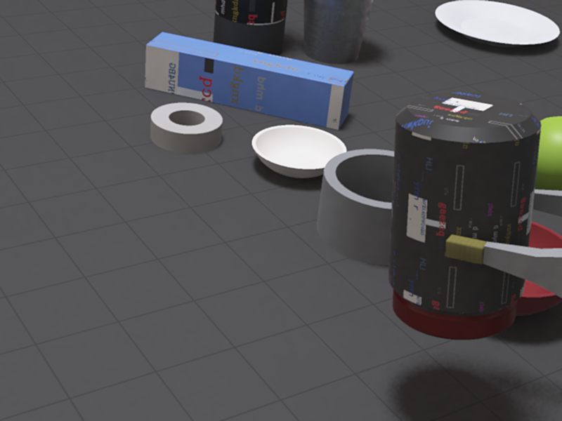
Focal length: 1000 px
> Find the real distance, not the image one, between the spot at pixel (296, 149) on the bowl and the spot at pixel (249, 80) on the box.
0.098 m
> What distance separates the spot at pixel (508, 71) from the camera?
1.095 m
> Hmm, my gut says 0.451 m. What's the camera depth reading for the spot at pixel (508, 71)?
1.095 m
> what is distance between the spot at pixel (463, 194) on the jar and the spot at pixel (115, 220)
0.325 m
